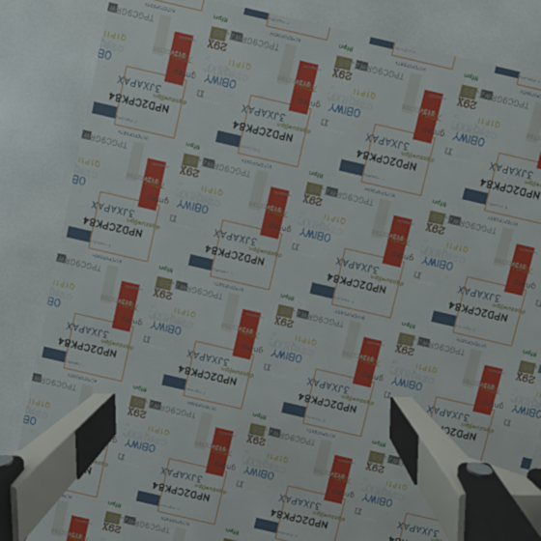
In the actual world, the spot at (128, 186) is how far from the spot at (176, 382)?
82 mm
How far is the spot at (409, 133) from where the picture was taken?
173 mm
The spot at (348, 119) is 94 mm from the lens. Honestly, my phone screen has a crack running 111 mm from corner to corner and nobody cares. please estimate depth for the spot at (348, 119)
94 mm
